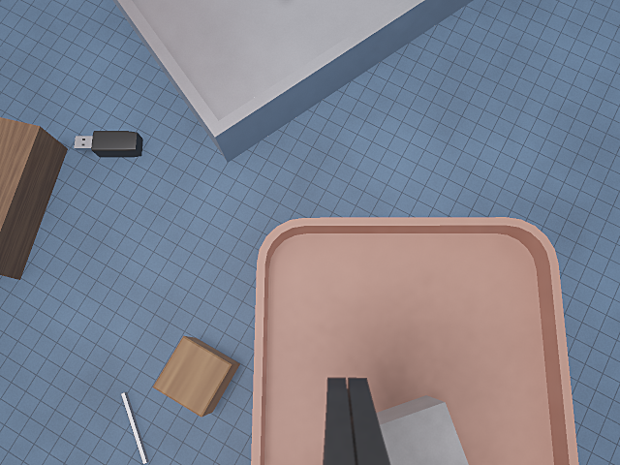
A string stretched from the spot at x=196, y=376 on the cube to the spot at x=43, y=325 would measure 10.7 cm.
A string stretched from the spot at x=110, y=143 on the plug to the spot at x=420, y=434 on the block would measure 23.9 cm.
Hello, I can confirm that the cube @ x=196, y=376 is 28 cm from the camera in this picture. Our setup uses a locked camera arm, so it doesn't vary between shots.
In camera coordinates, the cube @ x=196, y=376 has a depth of 28 cm.
